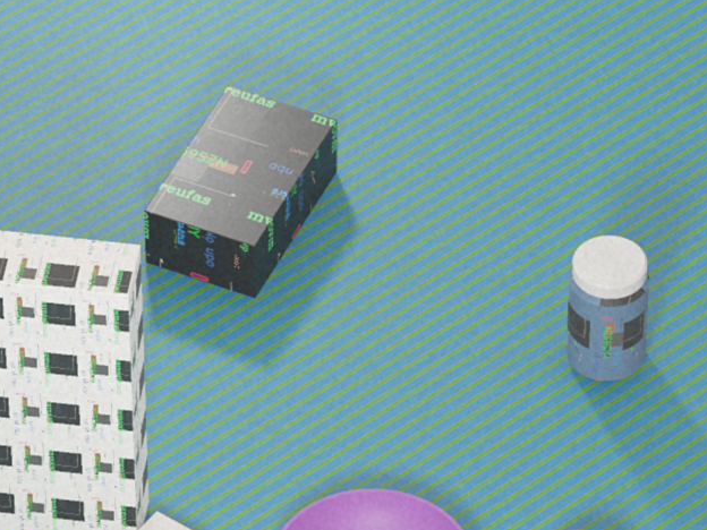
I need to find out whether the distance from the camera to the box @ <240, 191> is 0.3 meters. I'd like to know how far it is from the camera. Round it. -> Approx. 4.9 meters.
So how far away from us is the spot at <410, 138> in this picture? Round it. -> Approx. 5.1 meters.
